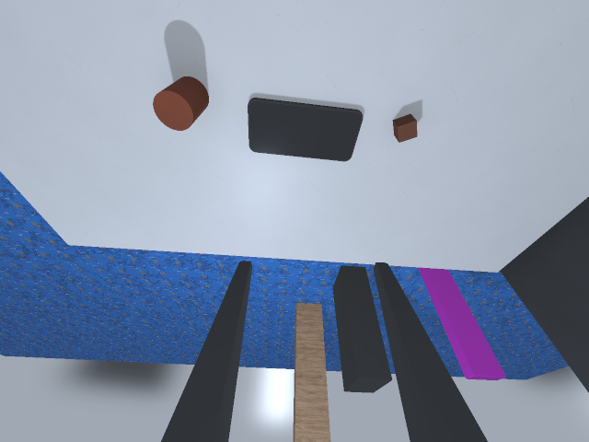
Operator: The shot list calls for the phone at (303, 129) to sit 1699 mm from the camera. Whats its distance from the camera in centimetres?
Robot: That's 31.3 cm.
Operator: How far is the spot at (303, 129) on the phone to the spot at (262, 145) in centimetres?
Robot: Looks like 6.1 cm.
